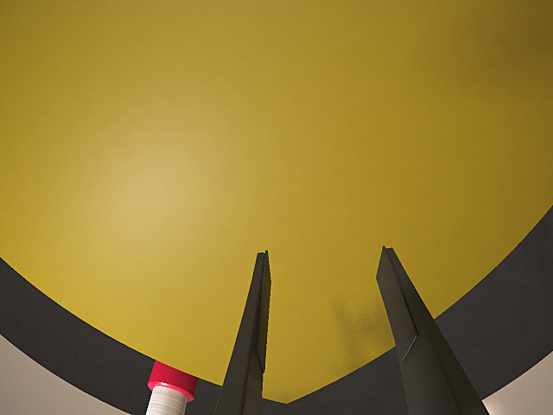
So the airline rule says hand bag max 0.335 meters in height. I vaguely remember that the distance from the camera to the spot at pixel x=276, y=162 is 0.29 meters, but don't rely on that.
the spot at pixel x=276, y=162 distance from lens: 0.198 meters
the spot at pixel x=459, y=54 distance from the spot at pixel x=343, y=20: 0.09 meters
